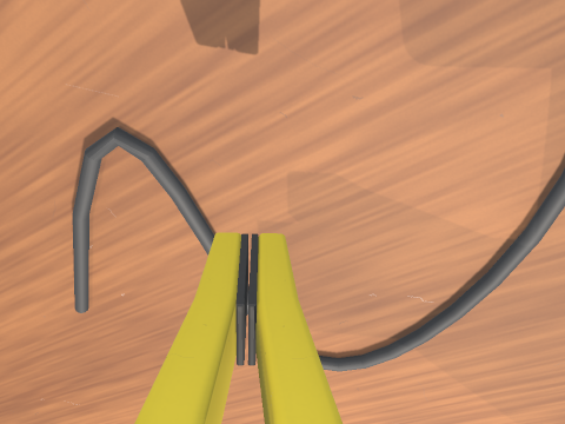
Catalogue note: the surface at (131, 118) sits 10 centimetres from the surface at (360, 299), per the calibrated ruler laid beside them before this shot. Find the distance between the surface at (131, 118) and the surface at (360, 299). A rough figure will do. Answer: 10 centimetres
